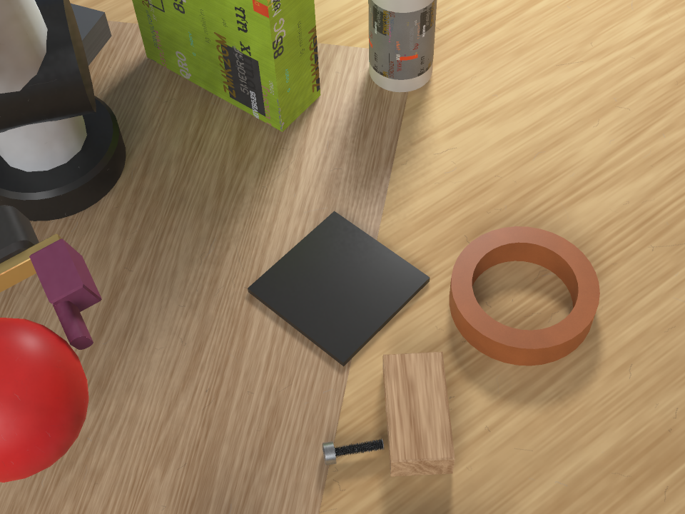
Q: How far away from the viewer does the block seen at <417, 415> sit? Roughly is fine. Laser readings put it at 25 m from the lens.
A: 25 m can't be right. It looks like about 25 inches.
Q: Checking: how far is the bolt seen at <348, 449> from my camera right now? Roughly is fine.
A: About 25 inches.
